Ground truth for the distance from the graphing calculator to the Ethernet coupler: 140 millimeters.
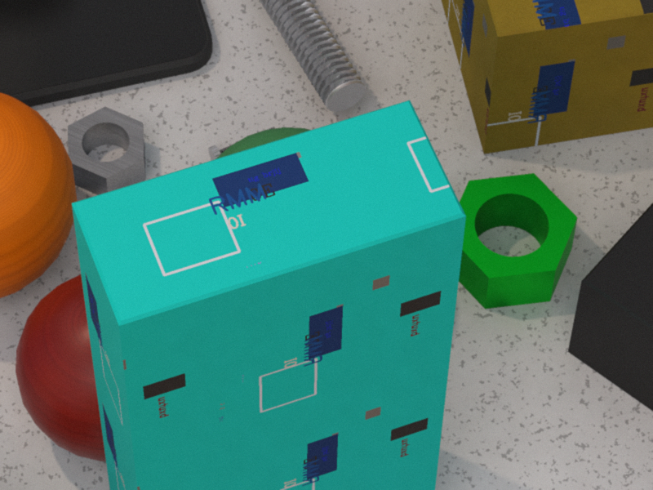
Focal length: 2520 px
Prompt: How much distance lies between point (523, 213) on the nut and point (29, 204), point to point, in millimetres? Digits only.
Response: 169

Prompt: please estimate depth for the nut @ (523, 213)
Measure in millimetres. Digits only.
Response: 850

